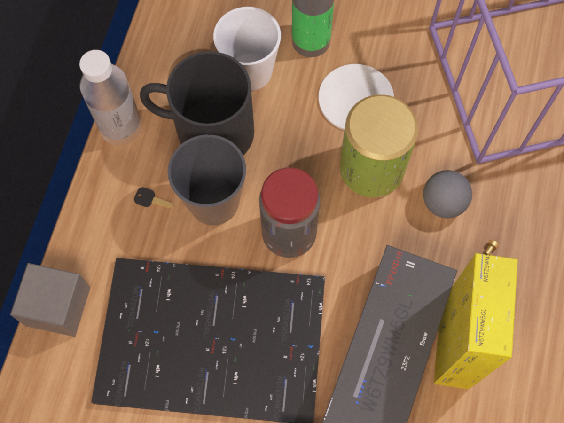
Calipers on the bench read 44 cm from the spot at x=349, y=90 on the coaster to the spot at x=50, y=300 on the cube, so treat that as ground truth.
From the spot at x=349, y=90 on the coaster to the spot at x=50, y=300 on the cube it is 44 cm.
